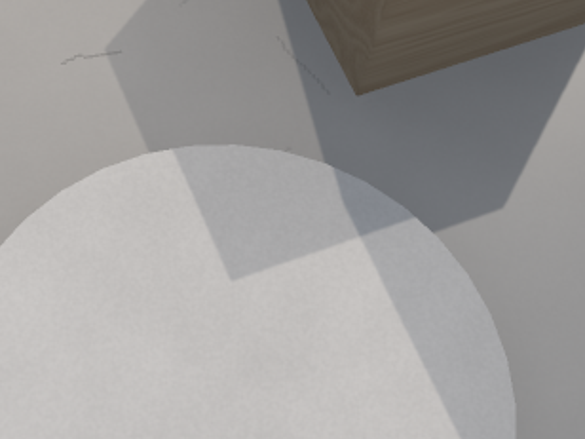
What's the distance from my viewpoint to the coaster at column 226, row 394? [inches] 7.2 inches
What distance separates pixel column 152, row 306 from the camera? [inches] 7.4 inches
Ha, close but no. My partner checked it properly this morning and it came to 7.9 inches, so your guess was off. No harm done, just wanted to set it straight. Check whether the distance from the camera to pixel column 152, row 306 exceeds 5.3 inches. Yes
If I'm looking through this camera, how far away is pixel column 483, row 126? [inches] 9.1 inches
